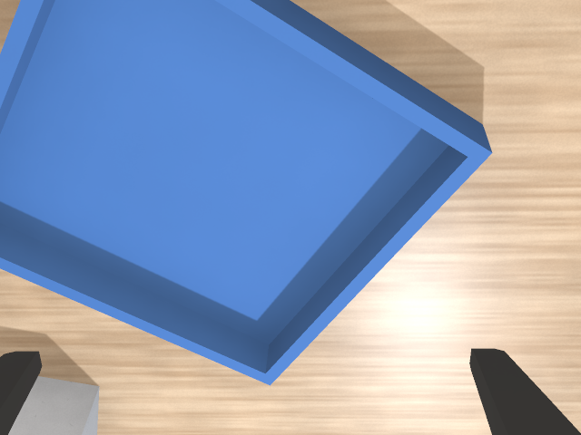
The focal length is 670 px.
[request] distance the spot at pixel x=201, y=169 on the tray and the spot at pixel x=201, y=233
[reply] 4 centimetres
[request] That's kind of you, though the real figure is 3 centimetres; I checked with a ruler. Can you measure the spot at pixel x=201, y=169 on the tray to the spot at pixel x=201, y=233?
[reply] 3 centimetres
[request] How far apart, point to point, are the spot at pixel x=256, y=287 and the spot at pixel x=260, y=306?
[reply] 1 centimetre
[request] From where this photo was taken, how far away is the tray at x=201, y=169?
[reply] 24 centimetres
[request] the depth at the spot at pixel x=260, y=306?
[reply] 28 centimetres
